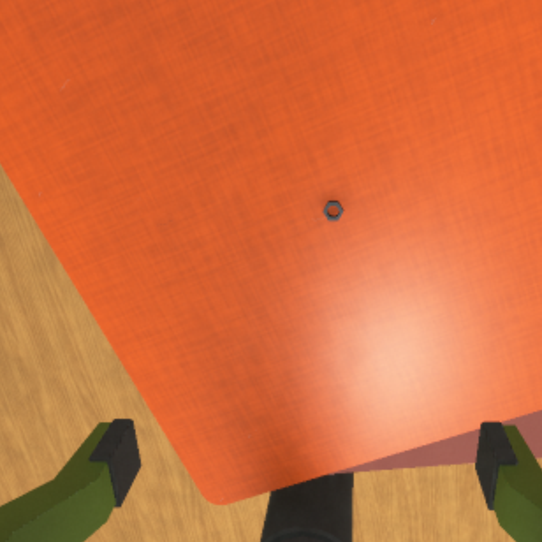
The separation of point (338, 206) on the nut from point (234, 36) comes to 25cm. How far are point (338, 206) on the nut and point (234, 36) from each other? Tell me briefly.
The direct distance between point (338, 206) on the nut and point (234, 36) works out to 25cm.
